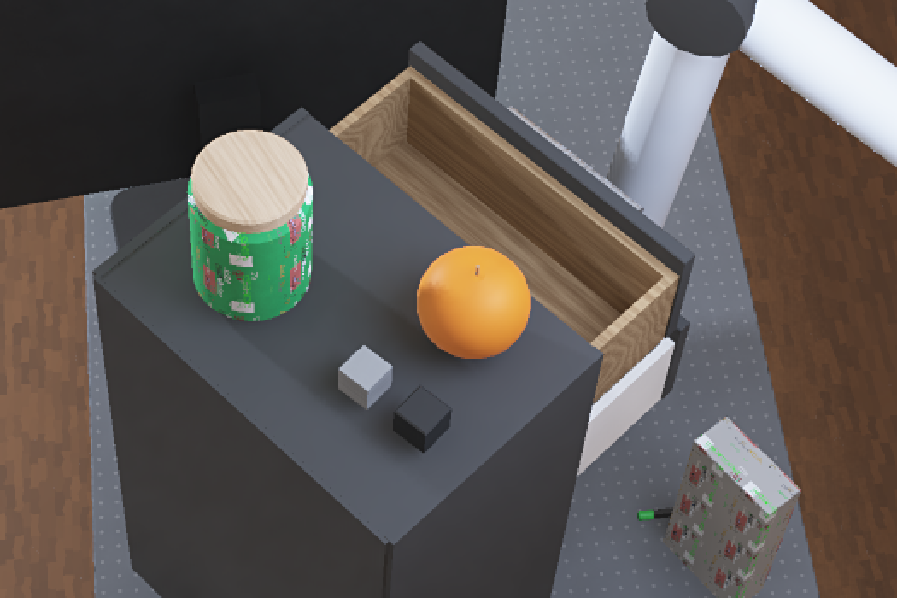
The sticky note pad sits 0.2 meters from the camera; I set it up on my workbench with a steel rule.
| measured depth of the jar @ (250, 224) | 1.52 meters |
